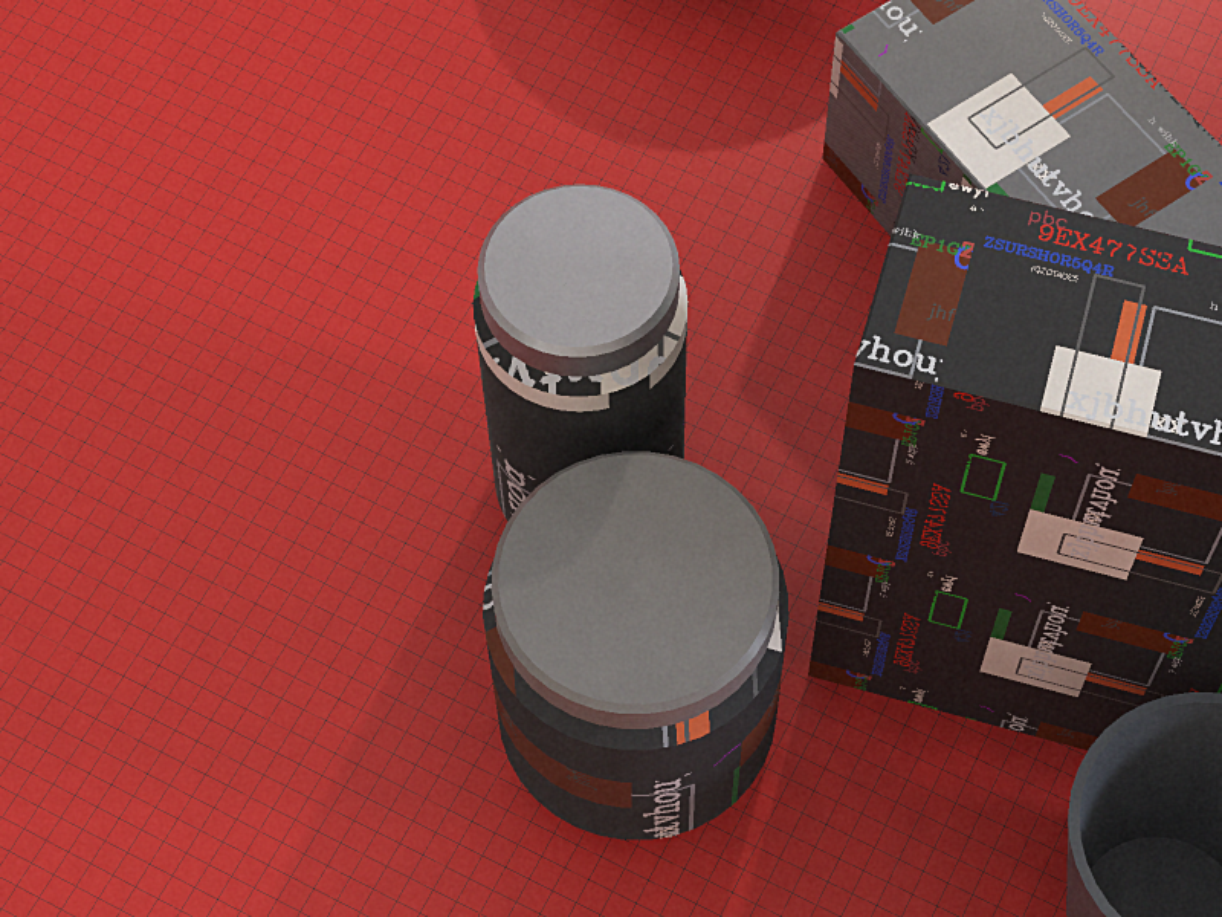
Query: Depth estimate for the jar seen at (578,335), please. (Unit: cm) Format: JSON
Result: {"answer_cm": 66.9}
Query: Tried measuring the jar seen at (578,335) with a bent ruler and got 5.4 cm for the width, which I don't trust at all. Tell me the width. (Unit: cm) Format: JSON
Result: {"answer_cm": 5.8}
